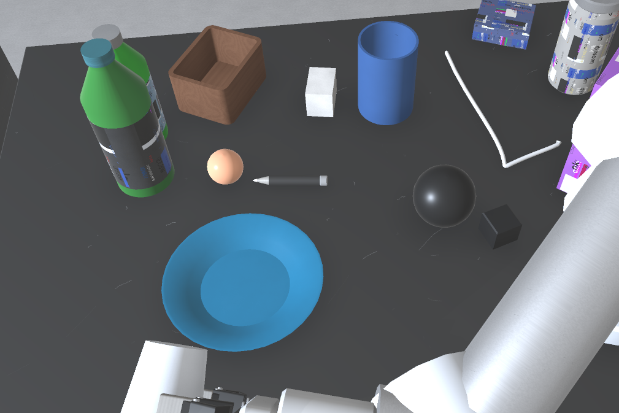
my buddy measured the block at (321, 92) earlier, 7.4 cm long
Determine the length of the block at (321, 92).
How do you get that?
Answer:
True span ≈ 7.4 cm (your figure)
No estimate is needed, so the answer is 7.4 cm.
